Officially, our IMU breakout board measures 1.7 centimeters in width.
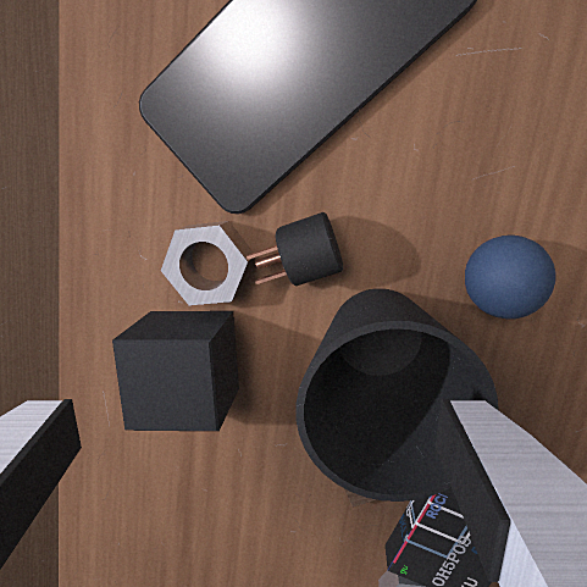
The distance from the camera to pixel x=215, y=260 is 25.3 centimeters.
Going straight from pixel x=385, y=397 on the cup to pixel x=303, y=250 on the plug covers 8.8 centimeters.
